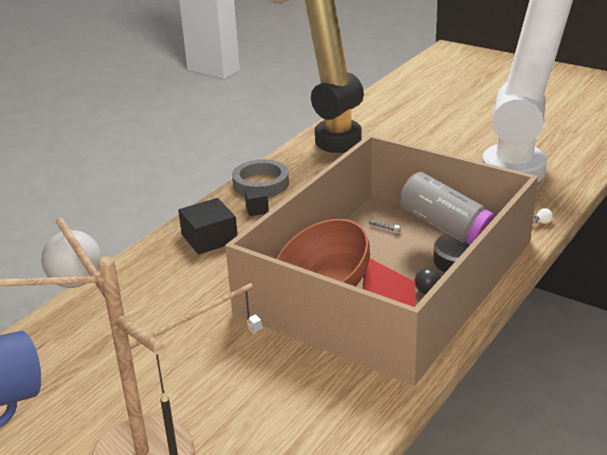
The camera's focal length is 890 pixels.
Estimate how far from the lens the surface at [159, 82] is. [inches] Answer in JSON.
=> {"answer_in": 146.6}
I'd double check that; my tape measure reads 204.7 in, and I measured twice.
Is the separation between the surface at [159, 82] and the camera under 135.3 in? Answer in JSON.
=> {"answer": false}
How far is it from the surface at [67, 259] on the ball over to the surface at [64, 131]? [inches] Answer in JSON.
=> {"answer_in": 136.8}
